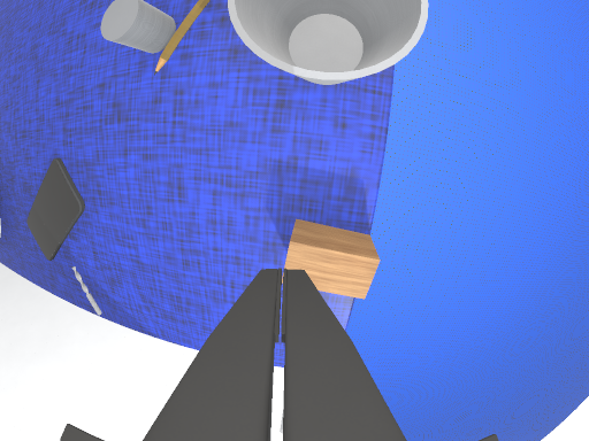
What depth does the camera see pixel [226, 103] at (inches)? 6.7 in.
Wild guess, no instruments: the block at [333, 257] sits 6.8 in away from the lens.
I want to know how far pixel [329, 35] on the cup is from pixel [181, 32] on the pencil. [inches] 4.2 in.
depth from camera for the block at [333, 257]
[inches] 6.2 in.
